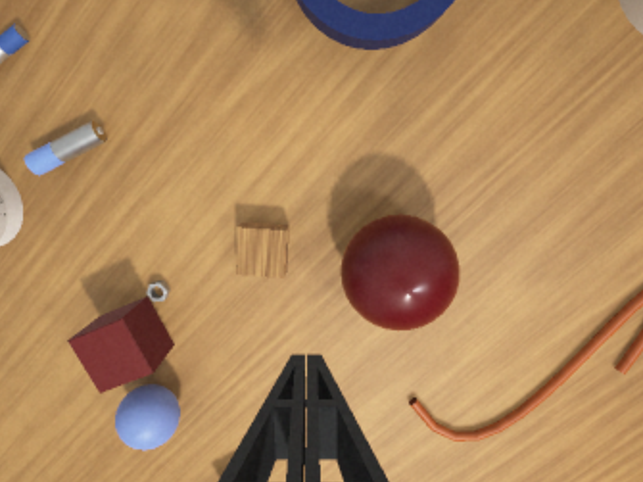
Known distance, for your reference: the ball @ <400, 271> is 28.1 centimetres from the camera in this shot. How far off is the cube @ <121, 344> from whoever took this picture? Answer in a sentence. The camera is separated from the cube @ <121, 344> by 33 centimetres.
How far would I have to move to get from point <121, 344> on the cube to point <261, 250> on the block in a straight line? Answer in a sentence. The direct distance between point <121, 344> on the cube and point <261, 250> on the block works out to 13.7 centimetres.
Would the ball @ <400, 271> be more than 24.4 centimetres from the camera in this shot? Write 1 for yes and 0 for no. 1
